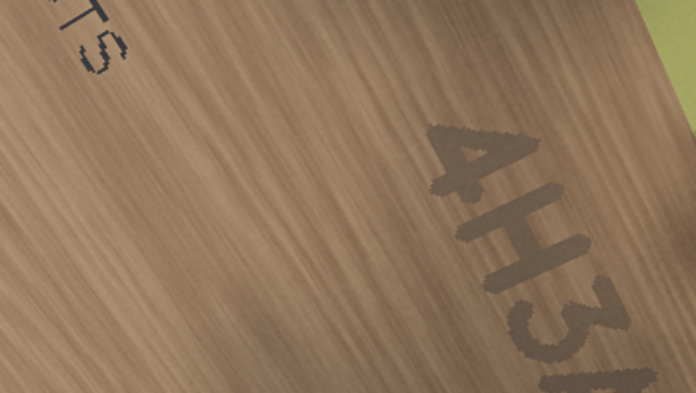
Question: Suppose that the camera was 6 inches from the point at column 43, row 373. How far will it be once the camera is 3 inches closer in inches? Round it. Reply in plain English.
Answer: That would be 3 inches.

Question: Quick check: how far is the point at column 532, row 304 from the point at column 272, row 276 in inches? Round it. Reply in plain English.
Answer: A string stretched from the point at column 532, row 304 to the point at column 272, row 276 would measure 2 inches.

